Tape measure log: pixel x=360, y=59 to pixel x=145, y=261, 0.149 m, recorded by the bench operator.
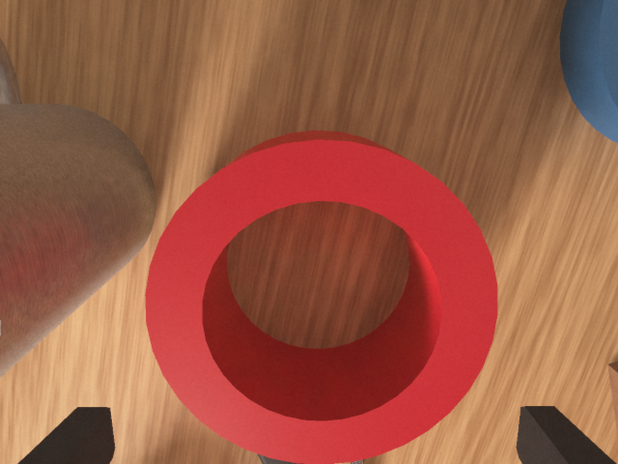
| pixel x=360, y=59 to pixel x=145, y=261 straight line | 0.149 m. |
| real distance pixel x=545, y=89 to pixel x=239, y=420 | 0.208 m. |
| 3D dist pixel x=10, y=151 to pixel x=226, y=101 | 0.104 m. |
